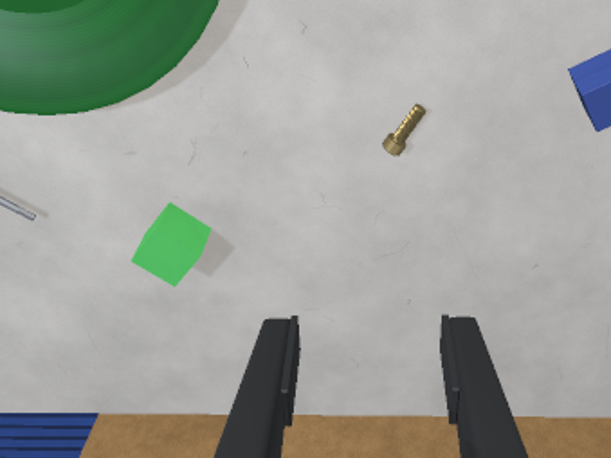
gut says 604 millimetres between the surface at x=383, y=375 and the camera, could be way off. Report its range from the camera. 520 millimetres
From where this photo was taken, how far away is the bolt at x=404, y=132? 400 millimetres
